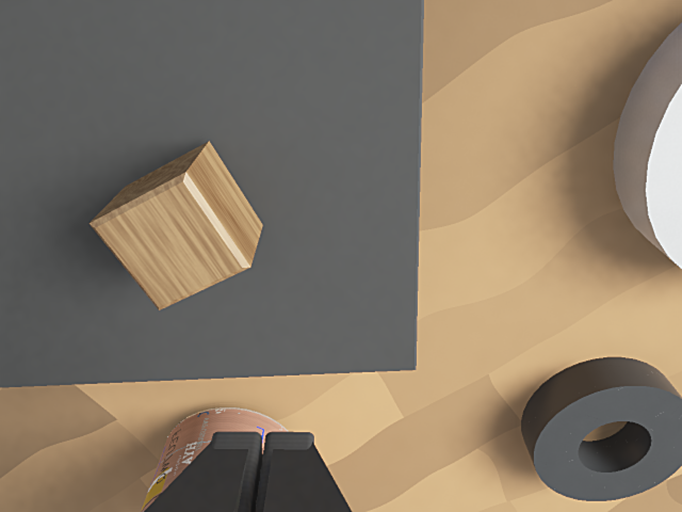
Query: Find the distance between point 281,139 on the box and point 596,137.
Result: 11.8 centimetres.
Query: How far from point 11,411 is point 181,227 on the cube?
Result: 18.8 centimetres.
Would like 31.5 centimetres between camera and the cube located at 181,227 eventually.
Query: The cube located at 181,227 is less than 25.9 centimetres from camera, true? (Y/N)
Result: Y.
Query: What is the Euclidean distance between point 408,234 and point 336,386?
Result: 11 centimetres.
